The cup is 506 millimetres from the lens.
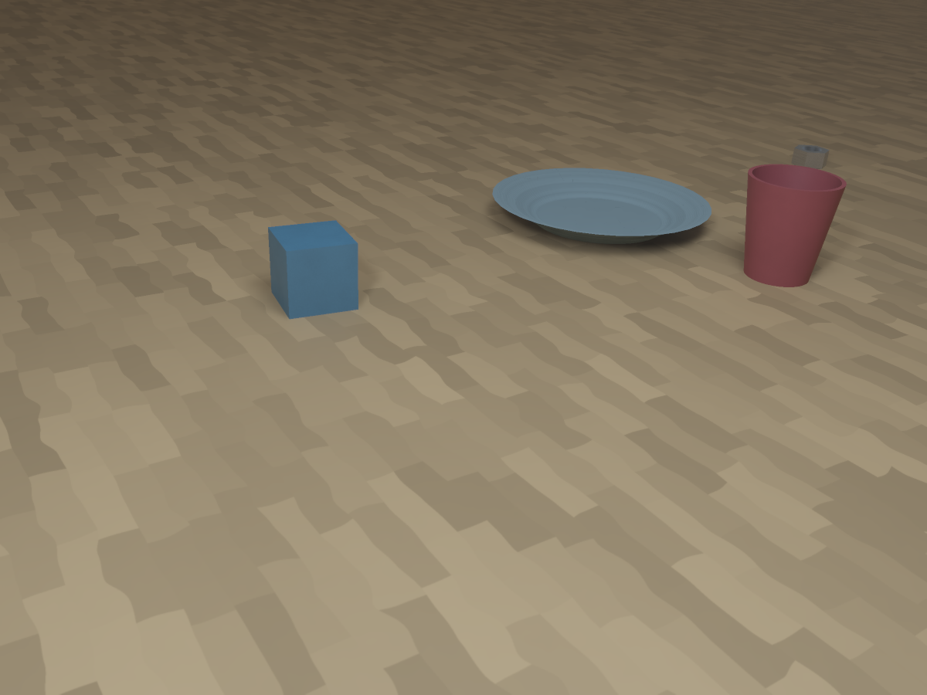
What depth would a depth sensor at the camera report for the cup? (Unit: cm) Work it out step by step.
Distance from the camera = 50.6 cm (from the question)
So the depth is 50.6 cm.
